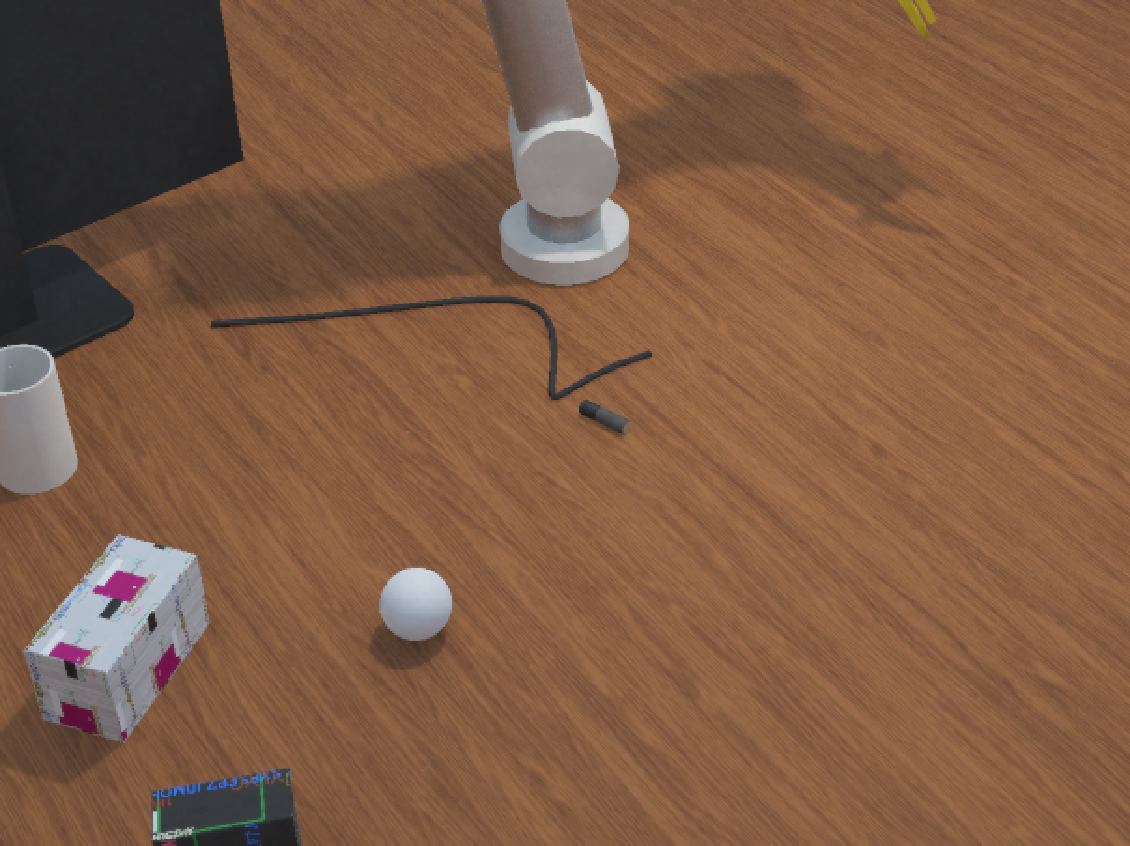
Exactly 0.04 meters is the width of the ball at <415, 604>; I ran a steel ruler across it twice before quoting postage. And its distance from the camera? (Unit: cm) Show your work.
Actual size: about 4.0 cm (given)
Endpoints: (390, 629), (441, 579)
Size in the image = sqrt((441 - 390)^2 + (629 - 579)^2) = 71 px
Focal length: about 1850 px
Depth = focal length * actual size / size in the image = 1850 * 4.0 / 71 = 104.2 cm
